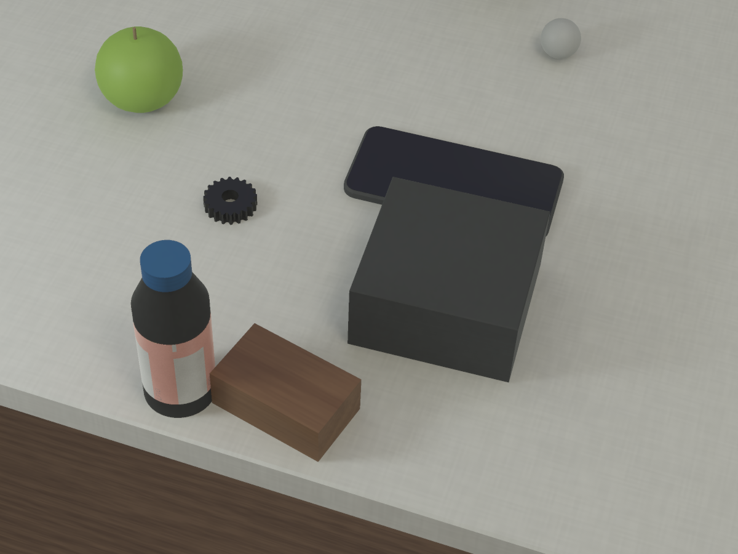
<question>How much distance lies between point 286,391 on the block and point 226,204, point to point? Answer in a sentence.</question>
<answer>The Euclidean distance from point 286,391 on the block to point 226,204 measures 19.1 centimetres.</answer>
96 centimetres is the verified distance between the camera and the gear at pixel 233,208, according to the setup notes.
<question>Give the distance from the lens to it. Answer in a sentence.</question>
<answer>The camera sees the gear at pixel 233,208 at a depth of 96 centimetres.</answer>
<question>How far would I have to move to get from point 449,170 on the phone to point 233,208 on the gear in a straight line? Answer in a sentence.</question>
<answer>The segment joining point 449,170 on the phone and point 233,208 on the gear has a length of 15.2 centimetres.</answer>
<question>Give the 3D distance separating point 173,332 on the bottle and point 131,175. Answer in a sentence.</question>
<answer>The distance from point 173,332 on the bottle to point 131,175 is 22.4 centimetres.</answer>
